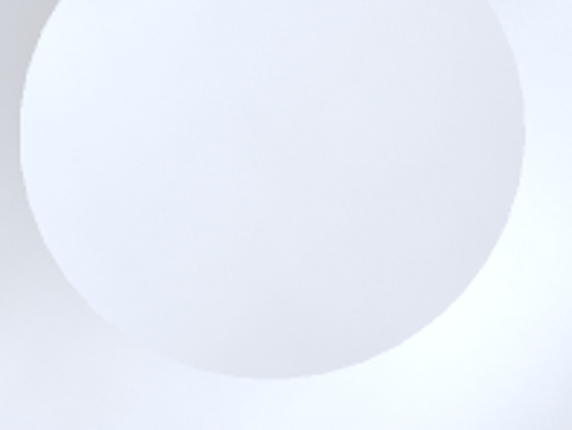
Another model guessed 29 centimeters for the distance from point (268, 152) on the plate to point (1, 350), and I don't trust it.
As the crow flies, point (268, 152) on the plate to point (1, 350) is 7 centimeters.
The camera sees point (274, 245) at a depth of 18 centimeters.
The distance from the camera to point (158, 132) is 18 centimeters.
